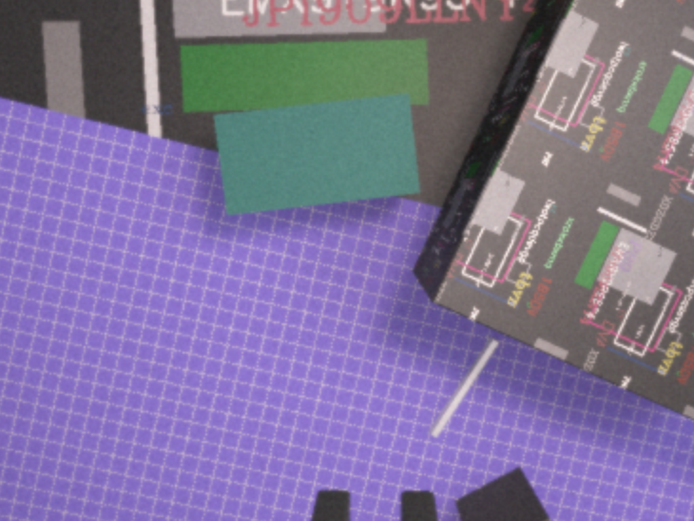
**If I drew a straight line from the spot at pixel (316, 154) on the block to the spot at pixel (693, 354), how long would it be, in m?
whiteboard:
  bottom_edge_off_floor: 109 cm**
0.17 m

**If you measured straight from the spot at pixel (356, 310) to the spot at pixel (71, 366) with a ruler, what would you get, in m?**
0.146 m

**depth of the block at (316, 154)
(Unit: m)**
0.307 m

